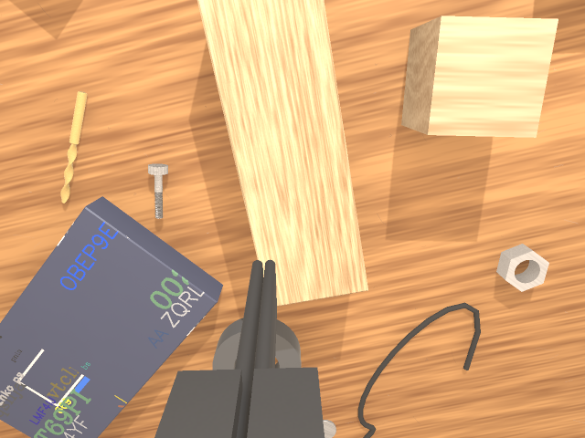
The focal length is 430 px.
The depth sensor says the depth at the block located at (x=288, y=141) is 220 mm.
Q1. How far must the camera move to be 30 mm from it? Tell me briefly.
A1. It works out to 190 mm.

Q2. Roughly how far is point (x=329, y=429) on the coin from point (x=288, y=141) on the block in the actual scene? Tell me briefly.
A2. It comes to 235 mm.

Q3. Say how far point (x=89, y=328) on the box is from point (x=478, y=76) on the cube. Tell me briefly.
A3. Straight line: 272 mm.

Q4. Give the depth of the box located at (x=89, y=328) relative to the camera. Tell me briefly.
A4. The depth is 282 mm.

